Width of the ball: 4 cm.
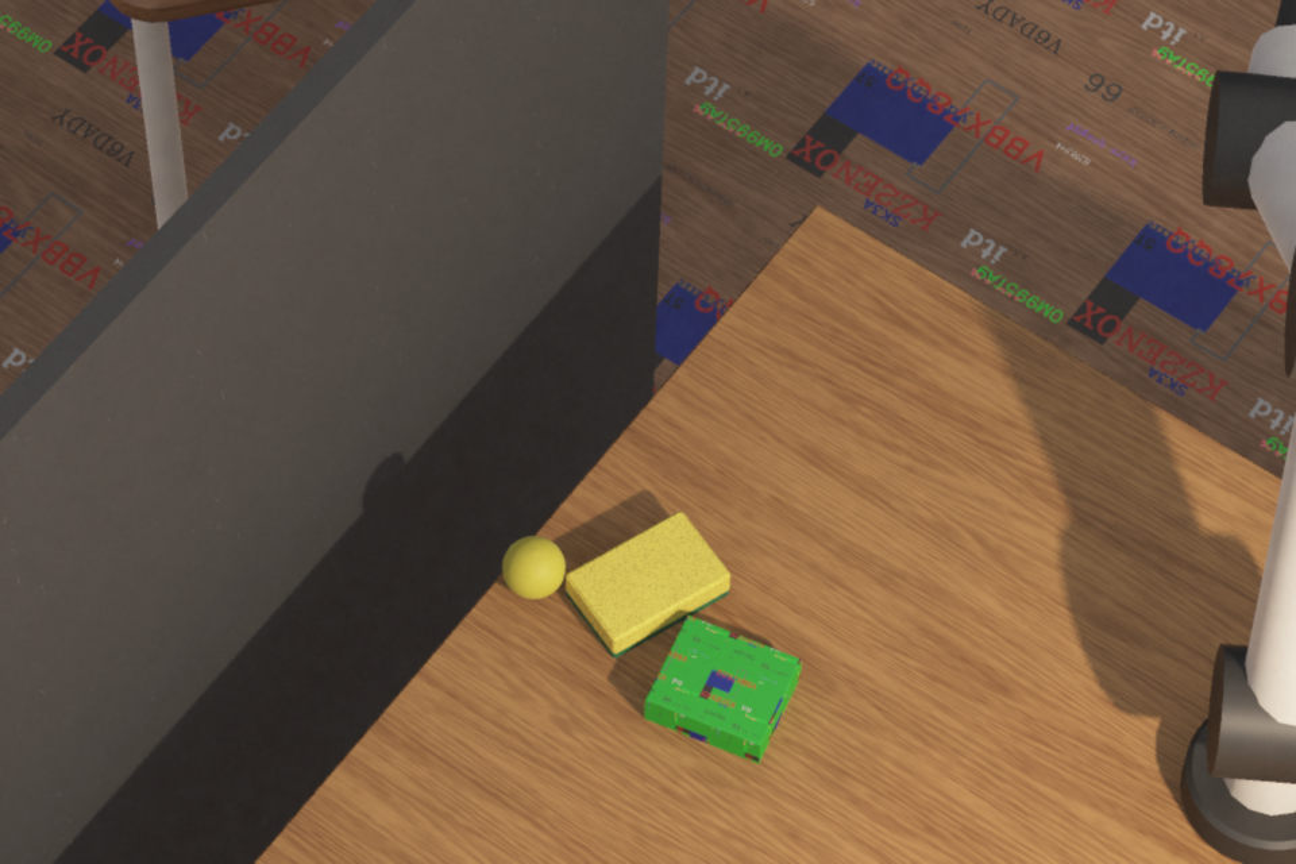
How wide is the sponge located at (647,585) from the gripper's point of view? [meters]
0.06 metres wide.
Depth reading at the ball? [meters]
2.87 metres from the camera.
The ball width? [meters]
You said it's 0.04 metres.
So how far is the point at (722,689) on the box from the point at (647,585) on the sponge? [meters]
I get 0.09 metres.
